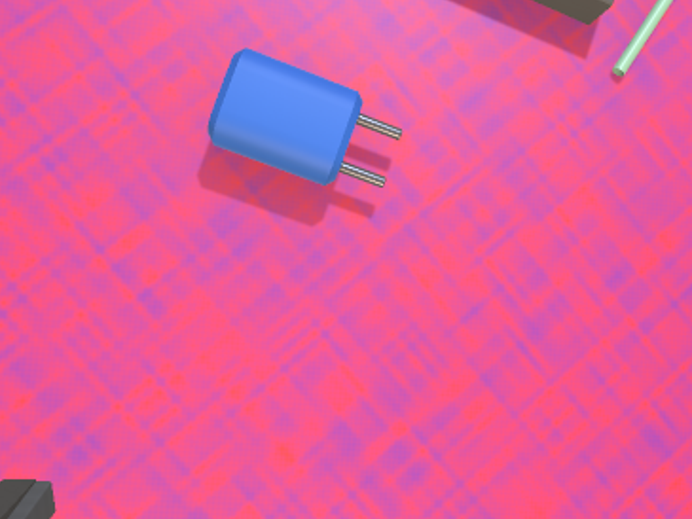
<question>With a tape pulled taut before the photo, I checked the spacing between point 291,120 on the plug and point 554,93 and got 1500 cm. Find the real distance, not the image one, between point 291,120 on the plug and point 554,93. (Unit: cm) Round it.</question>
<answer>1500 cm can't be right. It looks like about 11 cm.</answer>
